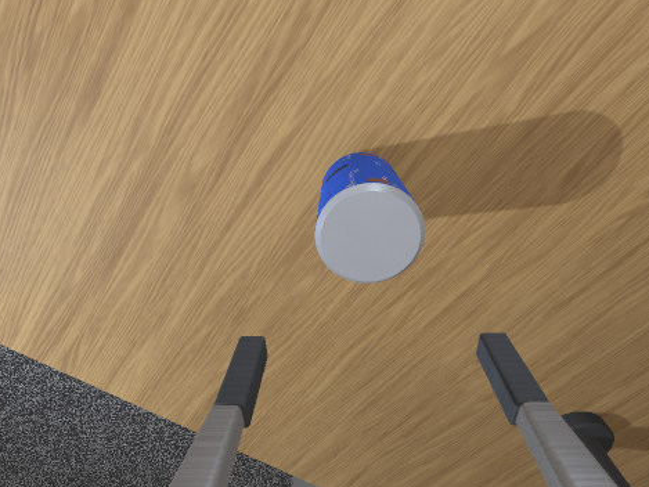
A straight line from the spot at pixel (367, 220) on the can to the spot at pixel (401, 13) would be 17.3 cm long.
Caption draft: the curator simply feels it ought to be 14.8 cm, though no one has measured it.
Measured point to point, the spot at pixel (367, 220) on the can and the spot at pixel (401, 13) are 17.3 cm apart.
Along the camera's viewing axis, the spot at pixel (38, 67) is 28 cm out.
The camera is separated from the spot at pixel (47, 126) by 30.1 cm.
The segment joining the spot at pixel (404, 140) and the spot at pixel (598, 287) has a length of 27.6 cm.
